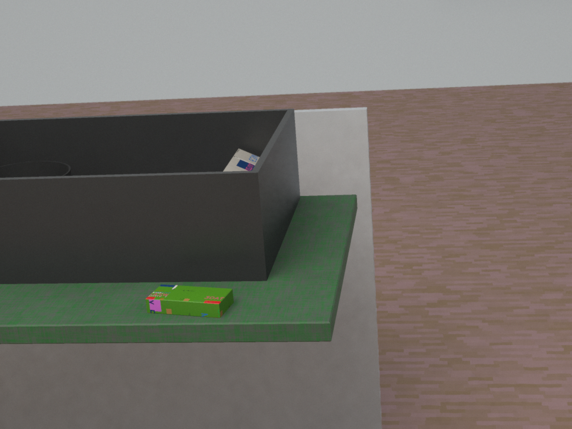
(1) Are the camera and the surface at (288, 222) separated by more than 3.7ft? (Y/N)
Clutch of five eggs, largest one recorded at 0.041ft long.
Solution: Y
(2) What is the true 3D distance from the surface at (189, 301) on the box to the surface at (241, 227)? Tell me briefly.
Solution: It's about 0.5ft.
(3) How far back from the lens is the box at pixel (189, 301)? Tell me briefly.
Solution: Roughly 4.8ft.
